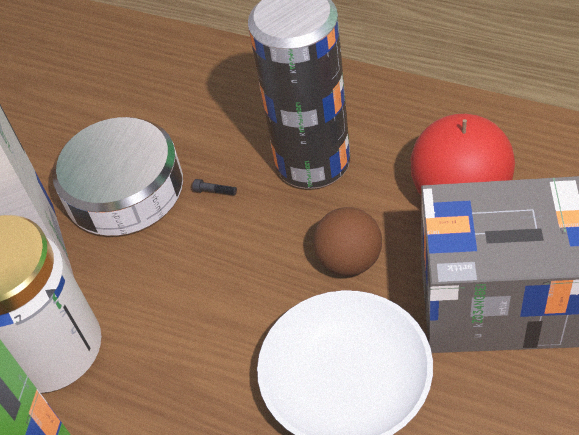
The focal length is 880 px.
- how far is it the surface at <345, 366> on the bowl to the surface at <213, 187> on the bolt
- approx. 16.6 centimeters
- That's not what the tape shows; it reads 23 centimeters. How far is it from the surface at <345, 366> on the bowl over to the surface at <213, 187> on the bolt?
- 23 centimeters
